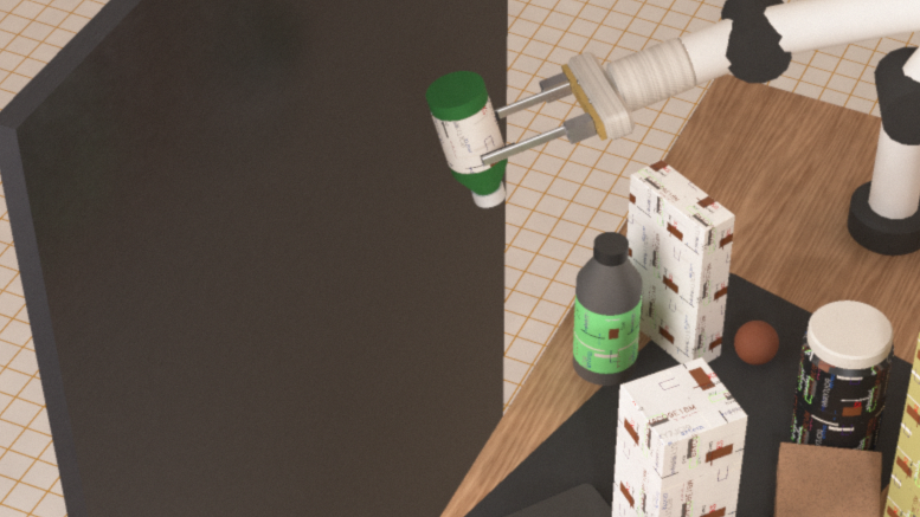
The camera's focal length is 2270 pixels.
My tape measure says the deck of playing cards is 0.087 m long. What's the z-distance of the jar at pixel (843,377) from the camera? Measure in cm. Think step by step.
Physical size ~ 12.4 cm
Edges: (834, 446), (854, 302)
Apparent size = sqrt((854 - 834)**2 + (446 - 302)**2) = 145 px
Distance = focal length * physical size / apparent size = 2270 * 12.4 / 145 = 194.1 cm
